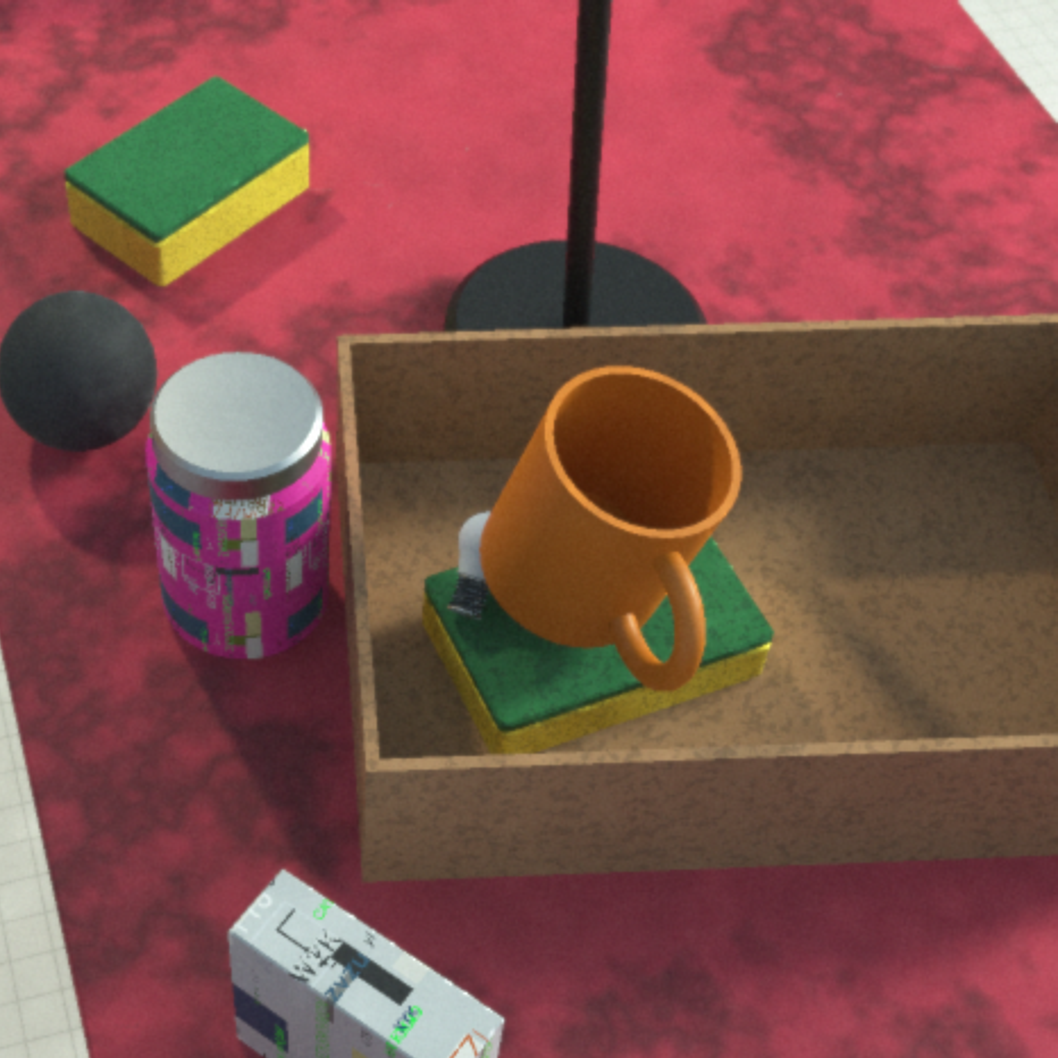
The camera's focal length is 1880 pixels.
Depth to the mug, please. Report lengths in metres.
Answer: 0.627
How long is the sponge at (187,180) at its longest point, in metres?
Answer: 0.106
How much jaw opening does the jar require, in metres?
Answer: 0.063
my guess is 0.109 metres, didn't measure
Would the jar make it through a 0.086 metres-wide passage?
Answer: Yes
